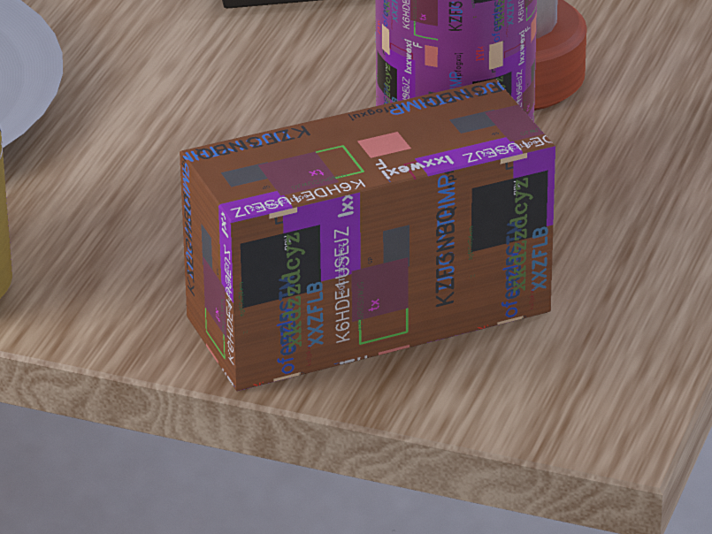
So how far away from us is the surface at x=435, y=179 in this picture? Roughly 1.52 m.
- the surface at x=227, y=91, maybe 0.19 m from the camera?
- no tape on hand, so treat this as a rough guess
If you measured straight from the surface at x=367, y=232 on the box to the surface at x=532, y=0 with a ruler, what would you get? Close to 0.15 m.
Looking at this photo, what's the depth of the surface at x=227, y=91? Maybe 1.75 m.
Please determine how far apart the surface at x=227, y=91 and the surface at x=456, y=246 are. roughly 0.25 m
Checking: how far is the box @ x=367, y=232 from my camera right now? Approximately 1.52 m.
